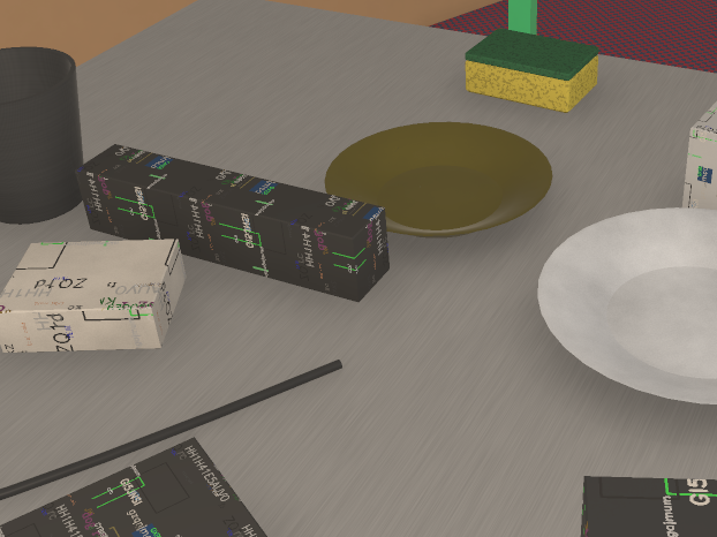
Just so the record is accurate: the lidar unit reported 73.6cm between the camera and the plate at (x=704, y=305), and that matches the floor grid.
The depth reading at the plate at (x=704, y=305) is 73.6cm.
